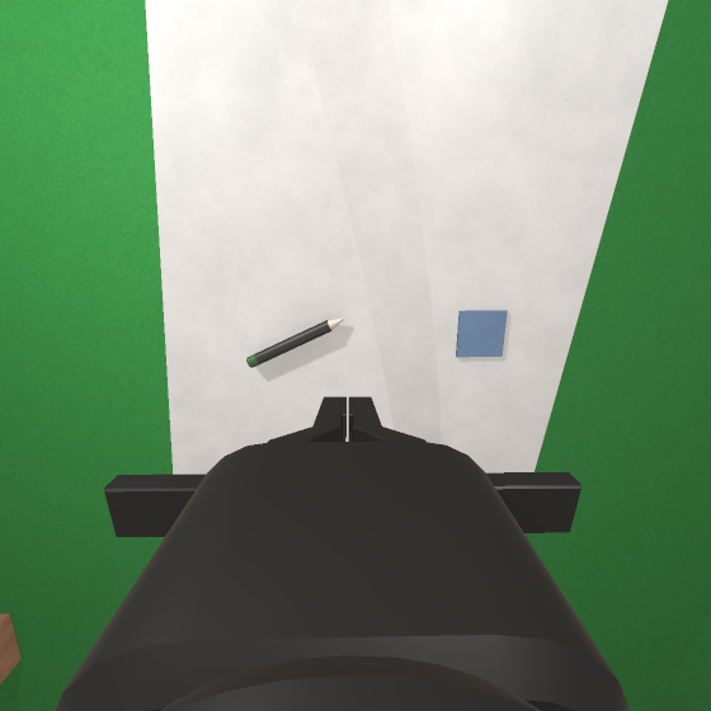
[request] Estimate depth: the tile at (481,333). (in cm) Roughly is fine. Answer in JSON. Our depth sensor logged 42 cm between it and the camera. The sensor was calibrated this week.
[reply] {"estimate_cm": 42}
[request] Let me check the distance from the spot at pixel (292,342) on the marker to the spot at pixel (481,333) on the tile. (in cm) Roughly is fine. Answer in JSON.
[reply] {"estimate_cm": 25}
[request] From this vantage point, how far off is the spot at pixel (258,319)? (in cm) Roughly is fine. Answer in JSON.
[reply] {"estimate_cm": 41}
